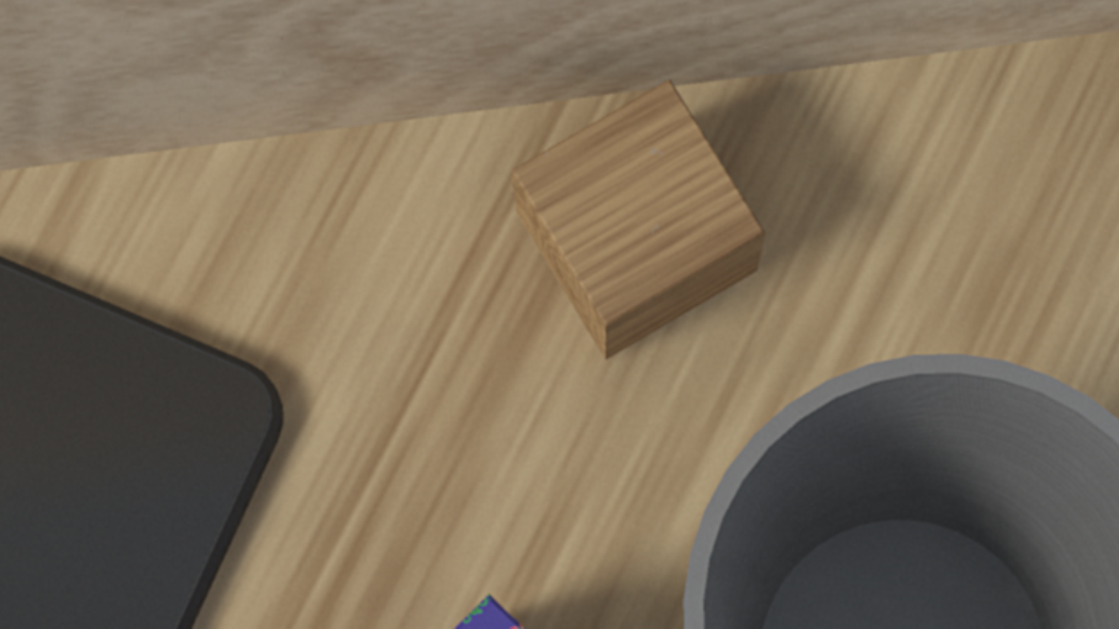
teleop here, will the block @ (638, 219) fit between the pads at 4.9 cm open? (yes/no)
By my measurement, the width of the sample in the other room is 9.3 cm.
Yes
